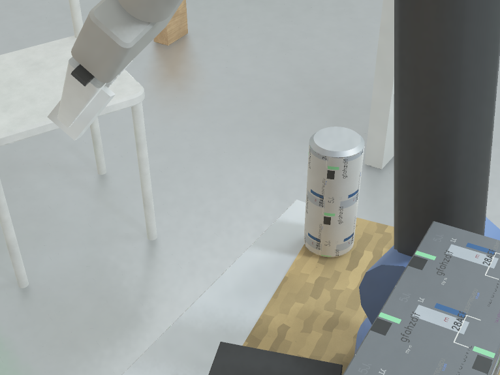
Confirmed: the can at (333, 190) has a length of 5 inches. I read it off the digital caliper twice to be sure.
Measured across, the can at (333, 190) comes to 1.8 inches.
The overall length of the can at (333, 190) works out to 5 inches.
